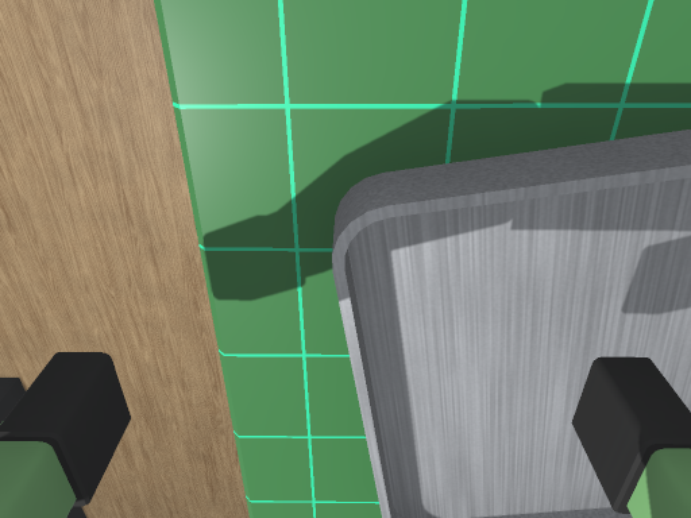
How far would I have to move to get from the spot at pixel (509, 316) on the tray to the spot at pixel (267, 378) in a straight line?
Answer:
Looks like 0.066 meters.
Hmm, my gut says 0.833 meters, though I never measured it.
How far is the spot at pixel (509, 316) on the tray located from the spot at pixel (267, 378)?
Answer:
0.066 meters
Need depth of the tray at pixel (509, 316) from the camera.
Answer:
Its depth is about 0.118 meters.
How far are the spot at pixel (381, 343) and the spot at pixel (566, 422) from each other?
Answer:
Roughly 0.06 meters in a straight line.
